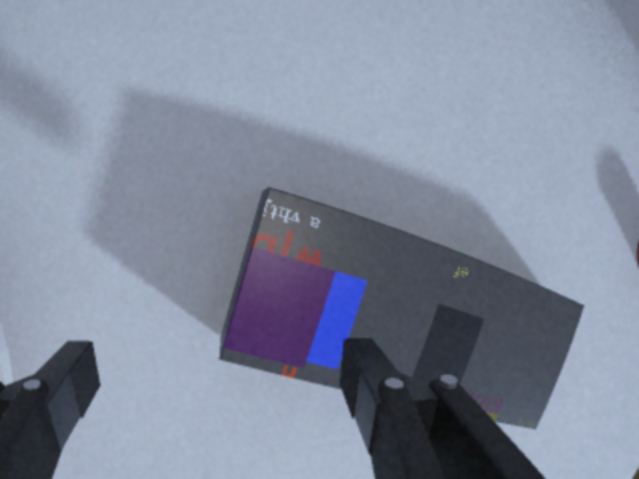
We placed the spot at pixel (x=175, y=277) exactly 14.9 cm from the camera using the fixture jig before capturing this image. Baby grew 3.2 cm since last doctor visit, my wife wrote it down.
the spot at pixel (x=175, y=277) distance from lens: 14.9 cm
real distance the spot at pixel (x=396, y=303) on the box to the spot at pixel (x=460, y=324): 2.7 cm
